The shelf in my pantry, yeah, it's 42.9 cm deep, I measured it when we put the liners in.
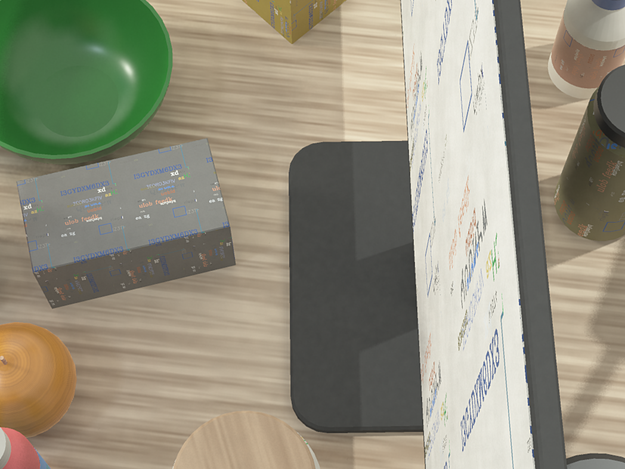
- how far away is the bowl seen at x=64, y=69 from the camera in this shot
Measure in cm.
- ~95.6 cm
